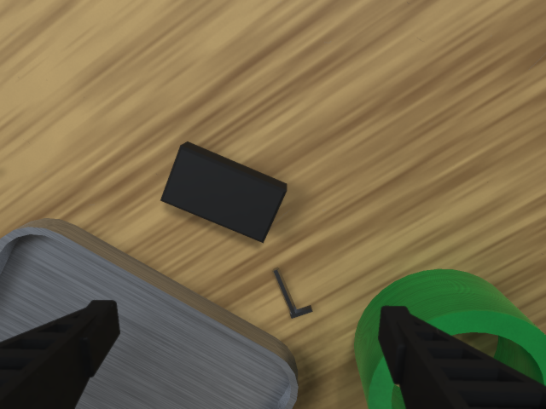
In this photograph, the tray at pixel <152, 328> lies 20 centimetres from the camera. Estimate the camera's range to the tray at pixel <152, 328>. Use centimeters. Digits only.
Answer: 20
